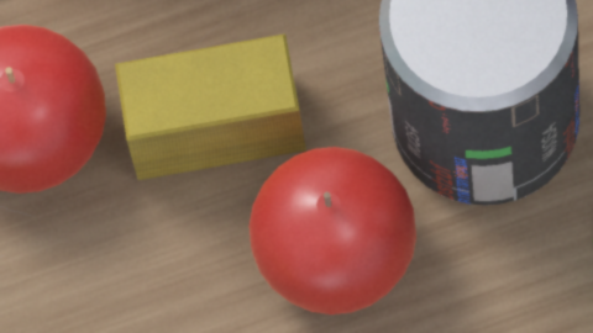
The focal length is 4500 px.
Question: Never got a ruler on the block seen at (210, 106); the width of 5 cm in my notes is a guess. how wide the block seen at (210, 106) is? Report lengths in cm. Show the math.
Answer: Depth: about 172.8 cm
Edge pixels: (125, 122), (295, 92)
Apparent size = sqrt((295 - 125)^2 + (122 - 92)^2) = 173 px
Physical size = depth * apparent size / focal length = 172.8 * 173 / 4500 = 6.6 cm
